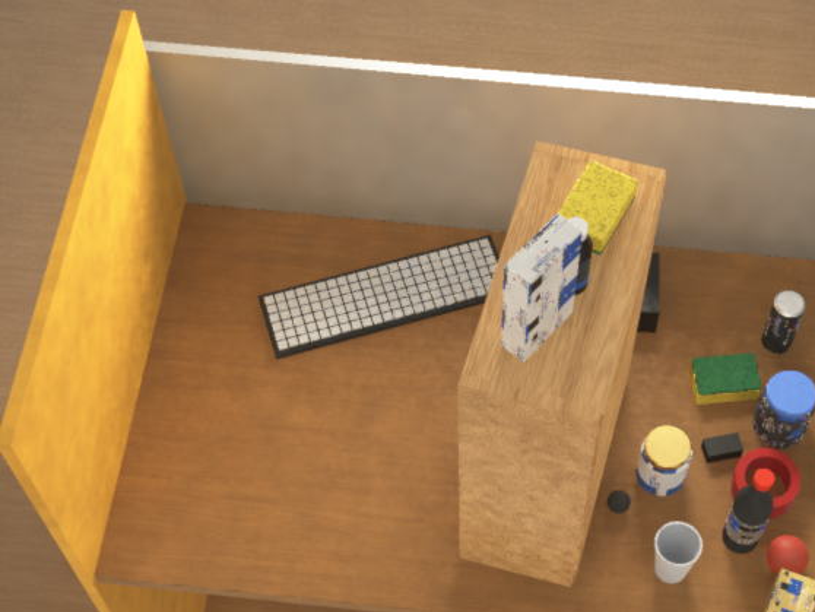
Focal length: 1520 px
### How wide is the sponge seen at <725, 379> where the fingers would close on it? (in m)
0.08 metres

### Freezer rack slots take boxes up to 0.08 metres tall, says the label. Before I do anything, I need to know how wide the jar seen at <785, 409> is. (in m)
0.09 metres

